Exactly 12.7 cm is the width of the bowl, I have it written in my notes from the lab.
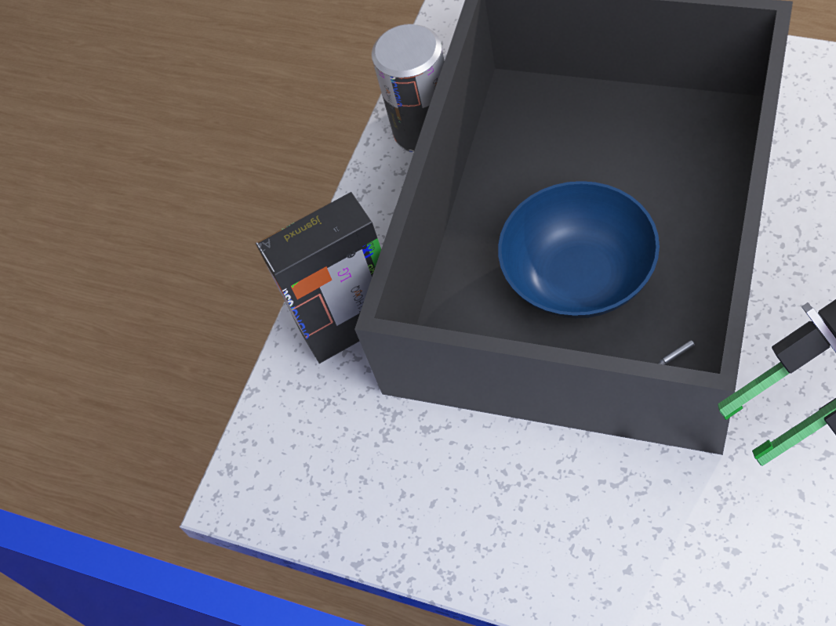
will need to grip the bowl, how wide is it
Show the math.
Real size = 12.7 cm (as stated)
No estimate is needed, so the answer is 12.7 cm.
